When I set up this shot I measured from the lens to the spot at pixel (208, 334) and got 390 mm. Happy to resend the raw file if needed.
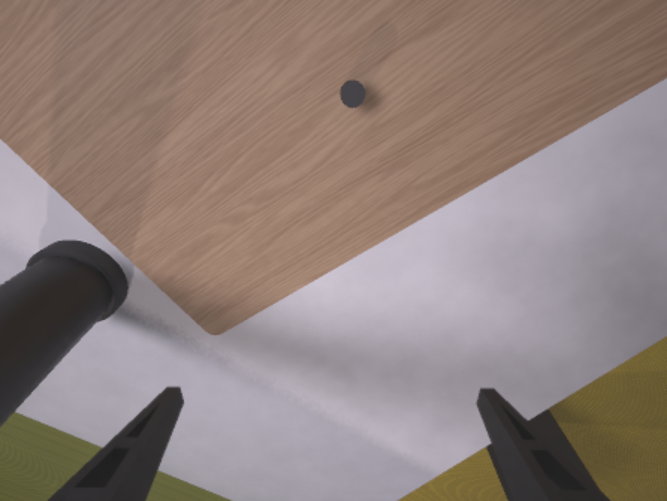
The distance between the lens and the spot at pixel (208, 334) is 390 mm.
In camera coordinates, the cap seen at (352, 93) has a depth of 258 mm.
